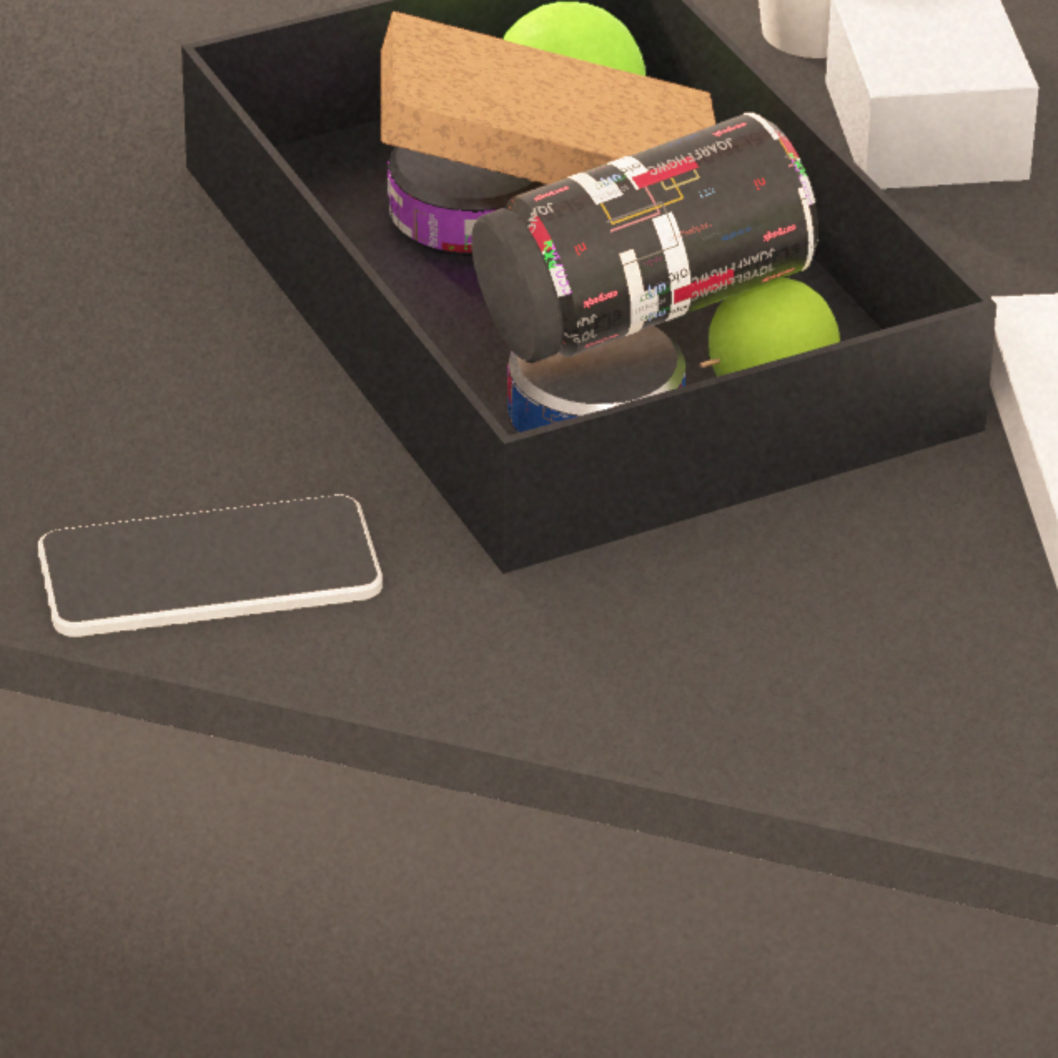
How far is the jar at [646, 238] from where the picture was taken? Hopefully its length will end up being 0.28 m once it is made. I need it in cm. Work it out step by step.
Real size ≈ 16.2 cm
Edge pixels: (484, 297), (808, 180)
Size in the image = √((808 - 484)² + (297 - 180)²) = 344 px
Focal length ≈ 4250 px
Distance = focal length · real size / size in the image = 4250 · 16.2 / 344 = 200.1 cm
